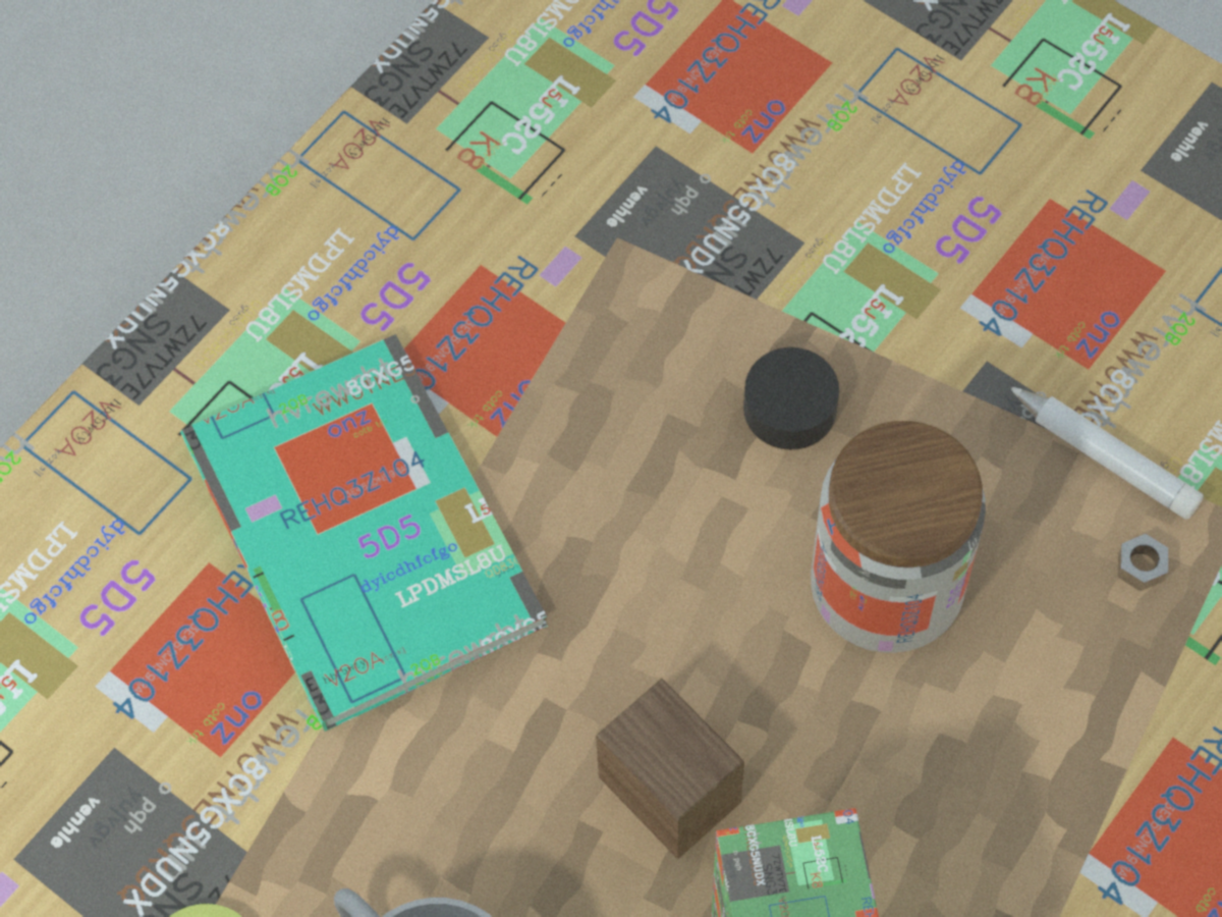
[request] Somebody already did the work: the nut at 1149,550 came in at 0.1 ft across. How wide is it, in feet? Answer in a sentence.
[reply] I'll go with the given 0.1 ft.
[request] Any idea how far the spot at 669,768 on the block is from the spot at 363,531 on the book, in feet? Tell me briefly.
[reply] Straight line: 0.9 ft.
